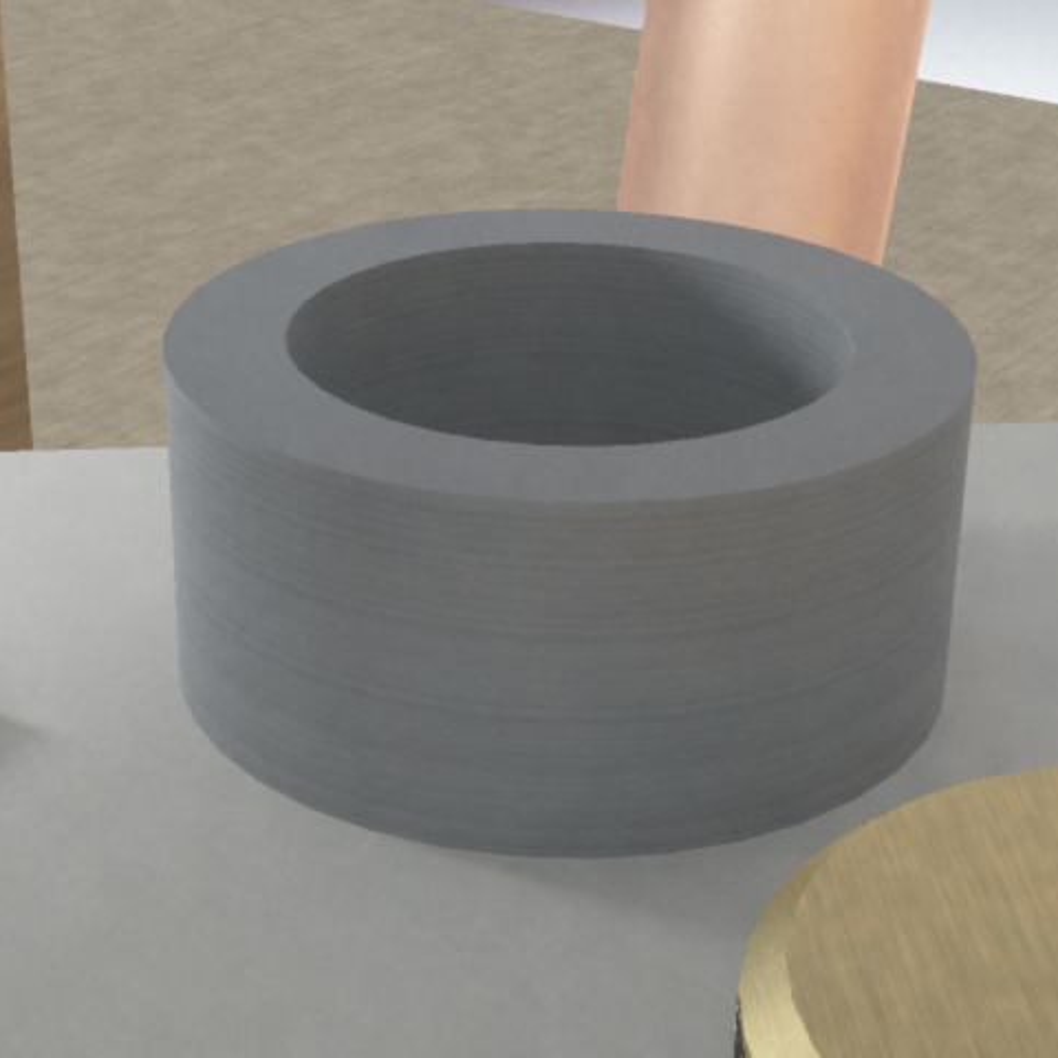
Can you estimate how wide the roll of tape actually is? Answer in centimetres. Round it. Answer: 10
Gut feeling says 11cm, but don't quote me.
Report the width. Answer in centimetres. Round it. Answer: 10
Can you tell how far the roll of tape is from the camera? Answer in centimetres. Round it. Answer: 29
